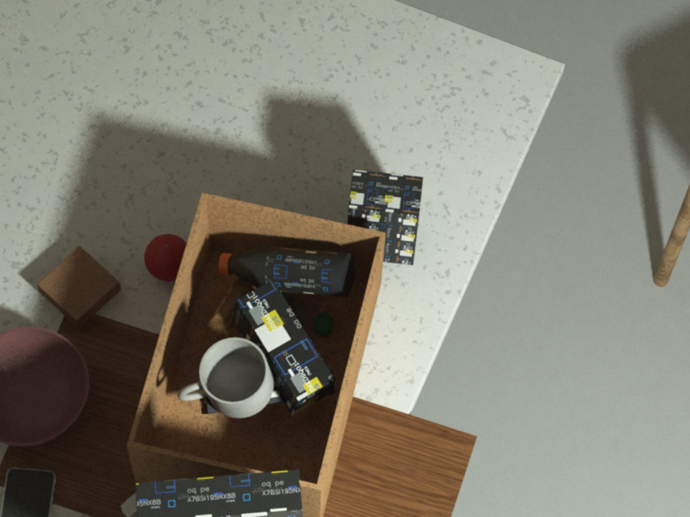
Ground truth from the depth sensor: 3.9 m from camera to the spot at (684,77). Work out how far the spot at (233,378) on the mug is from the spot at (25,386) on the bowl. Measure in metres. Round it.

0.3

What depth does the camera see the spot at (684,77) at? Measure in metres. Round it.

3.9

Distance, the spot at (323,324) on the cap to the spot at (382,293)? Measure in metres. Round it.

0.1

